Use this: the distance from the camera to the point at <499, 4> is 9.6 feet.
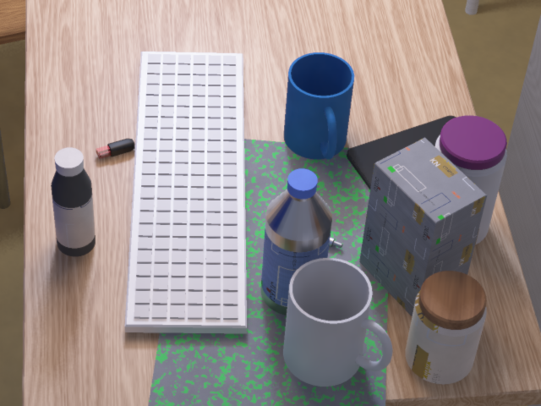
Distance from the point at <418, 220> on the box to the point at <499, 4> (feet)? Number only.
5.8
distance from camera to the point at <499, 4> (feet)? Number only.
9.6
